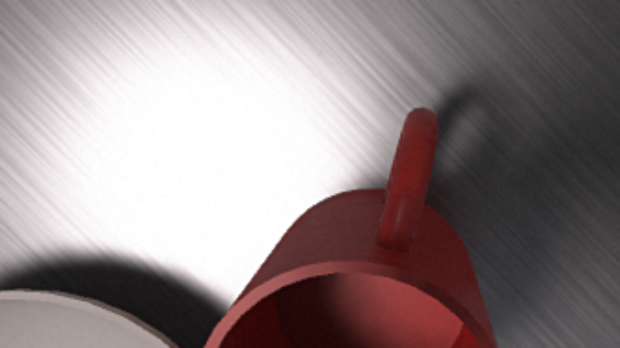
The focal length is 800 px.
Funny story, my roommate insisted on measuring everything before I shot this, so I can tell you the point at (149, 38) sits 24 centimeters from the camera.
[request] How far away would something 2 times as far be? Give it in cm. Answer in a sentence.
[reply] That would be 48 centimeters.
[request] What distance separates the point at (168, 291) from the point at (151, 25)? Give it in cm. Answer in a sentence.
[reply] It comes to 8.1 centimeters.
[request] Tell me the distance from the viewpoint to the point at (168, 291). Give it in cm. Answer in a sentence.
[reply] It's 25 centimeters away.
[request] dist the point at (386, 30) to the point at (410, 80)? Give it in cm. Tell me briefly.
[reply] Straight line: 1.6 centimeters.
